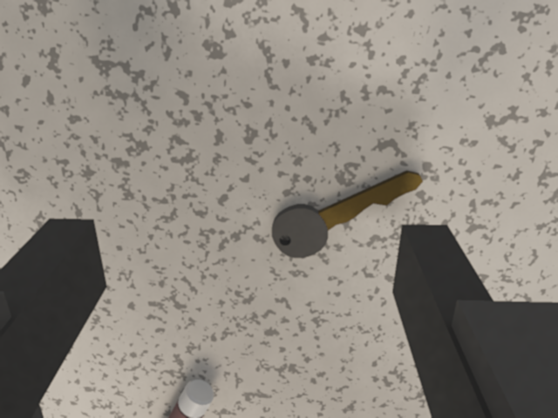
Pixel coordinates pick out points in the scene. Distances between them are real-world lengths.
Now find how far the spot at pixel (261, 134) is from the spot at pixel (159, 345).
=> 9.6 centimetres.
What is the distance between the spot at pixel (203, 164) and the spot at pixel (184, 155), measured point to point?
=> 0.7 centimetres.
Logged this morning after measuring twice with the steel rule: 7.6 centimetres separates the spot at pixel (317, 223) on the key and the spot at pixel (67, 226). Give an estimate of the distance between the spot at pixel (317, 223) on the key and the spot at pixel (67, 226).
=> 7.6 centimetres.
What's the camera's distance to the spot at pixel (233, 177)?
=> 15.3 centimetres.
